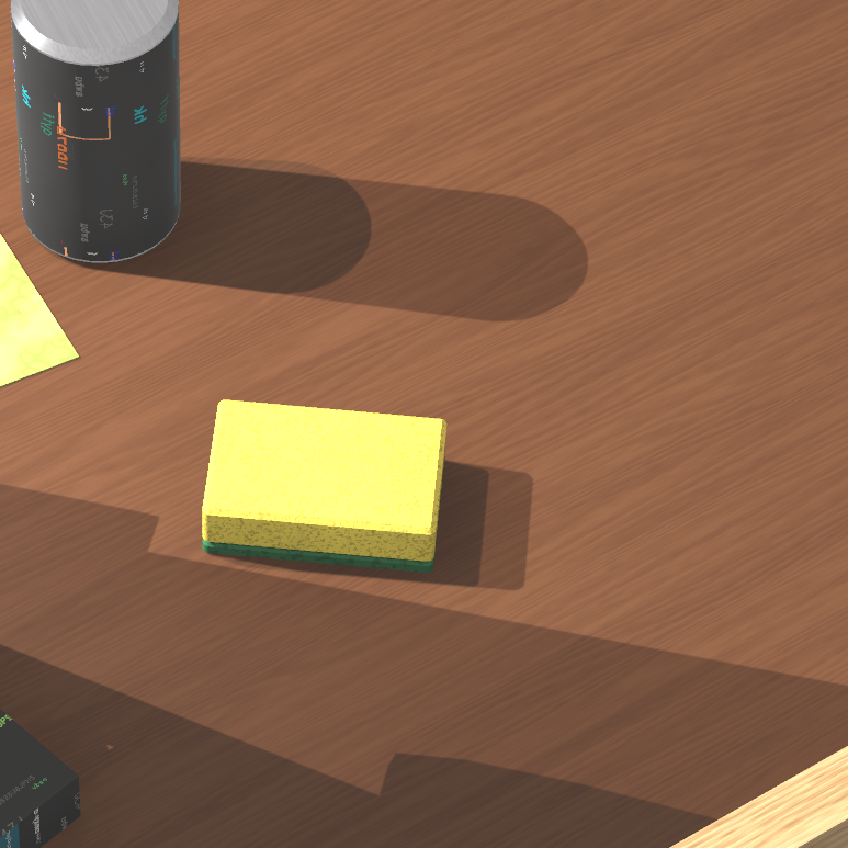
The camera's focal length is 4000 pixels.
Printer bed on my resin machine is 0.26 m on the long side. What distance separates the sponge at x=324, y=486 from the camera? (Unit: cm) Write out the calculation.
Real size ~ 9.0 cm
Edge pixels: (207, 475), (440, 496)
Size in pixels = sqrt((440 - 207)**2 + (496 - 475)**2) = 234 px
Distance = focal length * real size / size in pixels = 4000 * 9.0 / 234 = 153.8 cm
